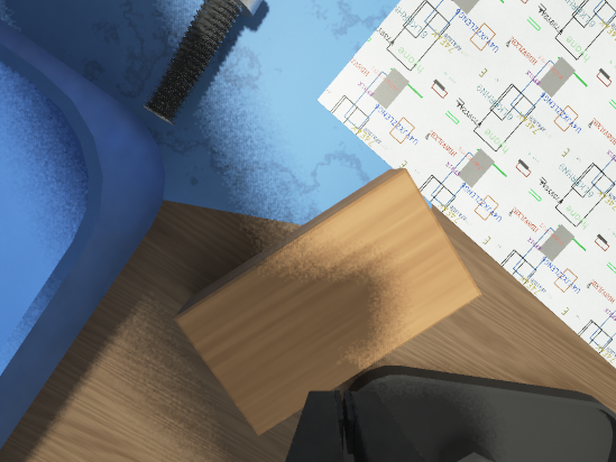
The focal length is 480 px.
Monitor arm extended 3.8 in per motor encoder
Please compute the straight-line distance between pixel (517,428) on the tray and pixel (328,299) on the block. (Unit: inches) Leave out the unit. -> 5.2
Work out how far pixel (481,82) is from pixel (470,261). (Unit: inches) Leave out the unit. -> 3.4
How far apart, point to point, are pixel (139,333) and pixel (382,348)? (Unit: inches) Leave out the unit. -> 4.6
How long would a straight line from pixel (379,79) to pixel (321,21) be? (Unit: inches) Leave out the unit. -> 1.4
